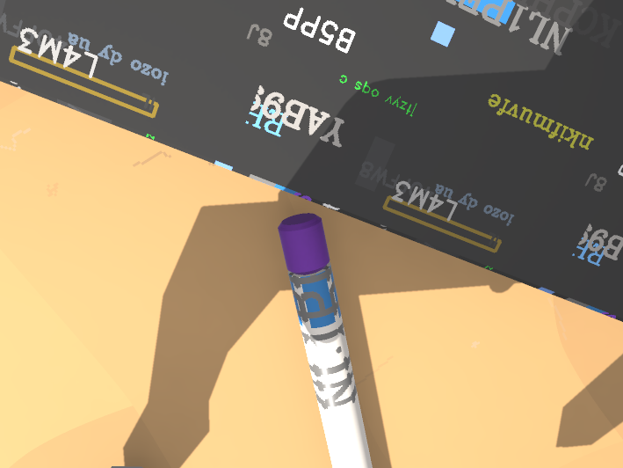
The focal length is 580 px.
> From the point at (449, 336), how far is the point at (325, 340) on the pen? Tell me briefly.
approx 3.3 cm
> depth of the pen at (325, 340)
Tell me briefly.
Roughly 12.5 cm.
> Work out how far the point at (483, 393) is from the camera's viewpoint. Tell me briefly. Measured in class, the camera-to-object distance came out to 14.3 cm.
It's 14.3 cm, as stated.
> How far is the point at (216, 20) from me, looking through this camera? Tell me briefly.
The depth is 9.2 cm.
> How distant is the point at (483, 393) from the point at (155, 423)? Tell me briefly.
Straight line: 8 cm.
